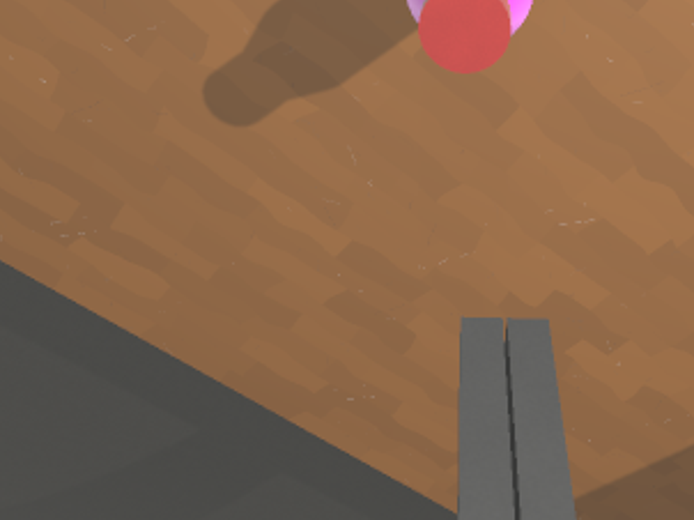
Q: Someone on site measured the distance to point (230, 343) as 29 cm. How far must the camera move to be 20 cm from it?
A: Going by the figure you gave, it's 9 cm.
